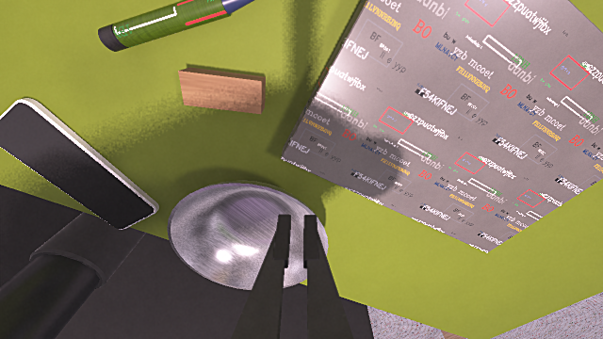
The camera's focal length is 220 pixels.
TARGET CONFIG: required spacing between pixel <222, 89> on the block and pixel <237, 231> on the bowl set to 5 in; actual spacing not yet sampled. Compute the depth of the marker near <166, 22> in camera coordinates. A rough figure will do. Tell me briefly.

Roughly 6 in.

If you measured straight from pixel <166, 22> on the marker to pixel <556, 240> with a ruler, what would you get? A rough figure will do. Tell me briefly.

Approximately 18 in.

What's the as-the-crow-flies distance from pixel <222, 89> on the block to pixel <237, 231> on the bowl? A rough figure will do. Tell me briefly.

roughly 7 in

